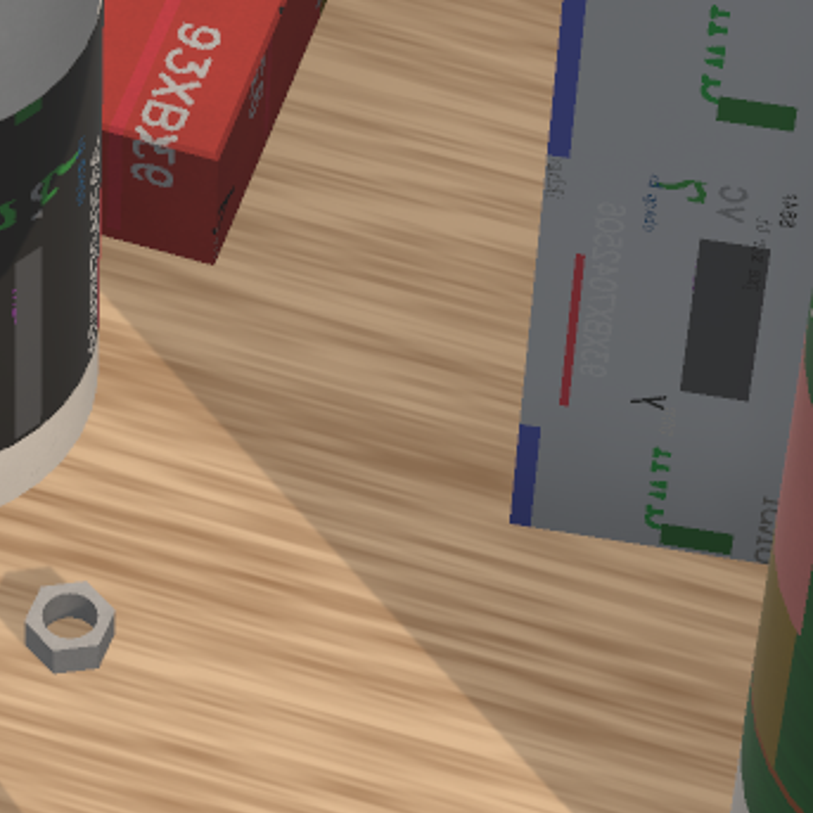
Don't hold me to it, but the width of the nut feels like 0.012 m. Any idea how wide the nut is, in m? 0.014
